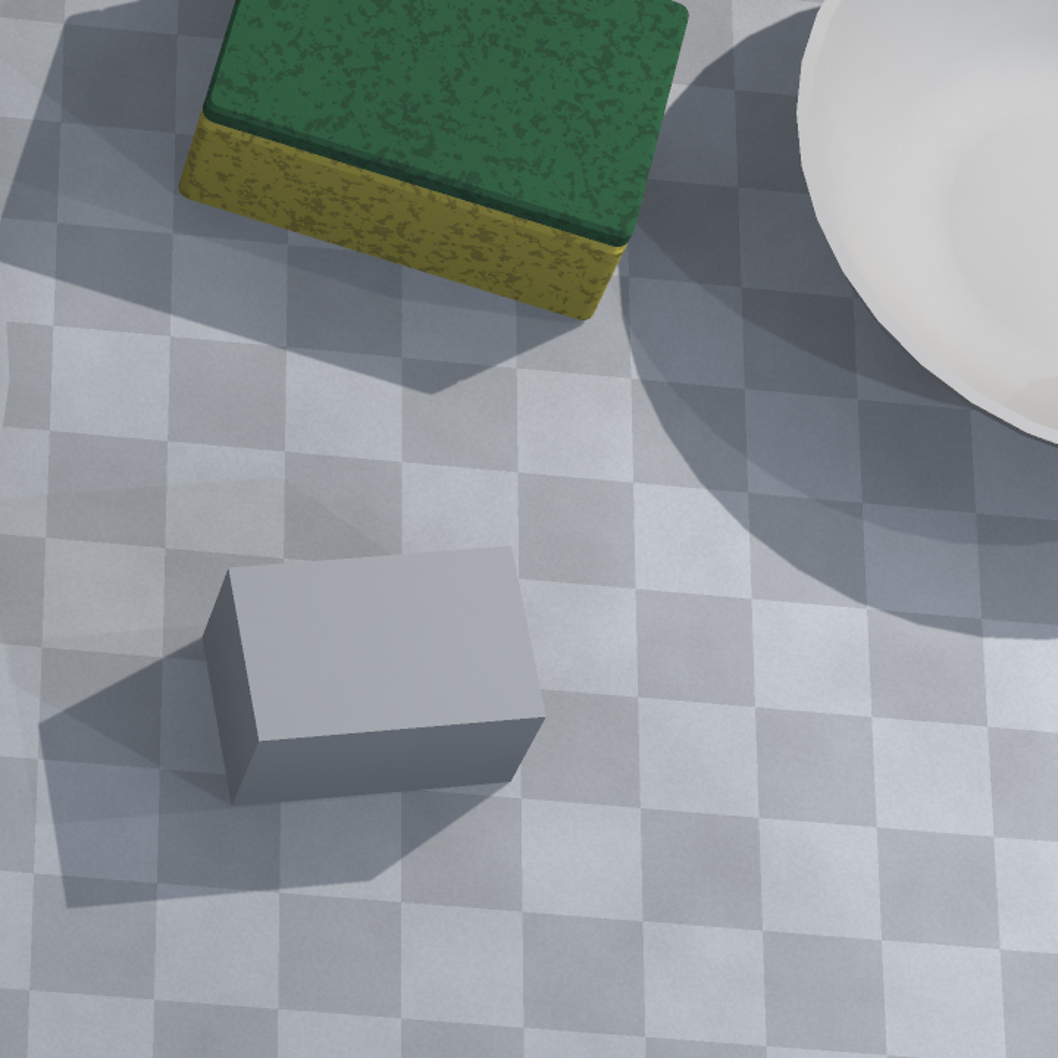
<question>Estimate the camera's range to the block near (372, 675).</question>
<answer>about 986 millimetres</answer>
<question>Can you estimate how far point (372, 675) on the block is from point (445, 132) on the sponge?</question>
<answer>about 122 millimetres</answer>
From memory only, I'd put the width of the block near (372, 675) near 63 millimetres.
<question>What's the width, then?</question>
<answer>about 65 millimetres</answer>
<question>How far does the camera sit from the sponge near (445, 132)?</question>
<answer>about 1036 millimetres</answer>
